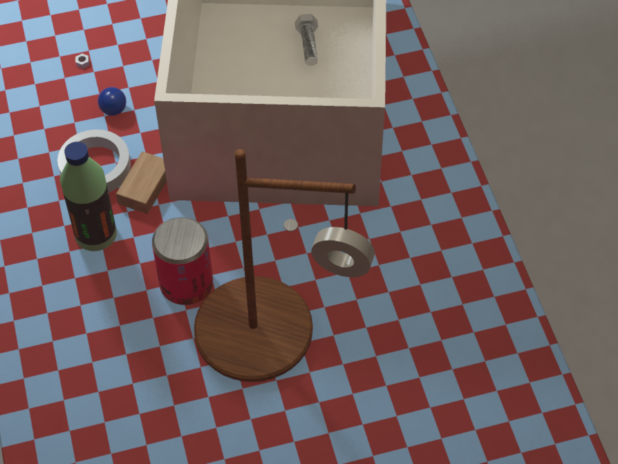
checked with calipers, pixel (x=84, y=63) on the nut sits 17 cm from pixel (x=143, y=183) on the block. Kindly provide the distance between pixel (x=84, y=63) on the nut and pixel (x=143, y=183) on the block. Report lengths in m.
0.17 m.
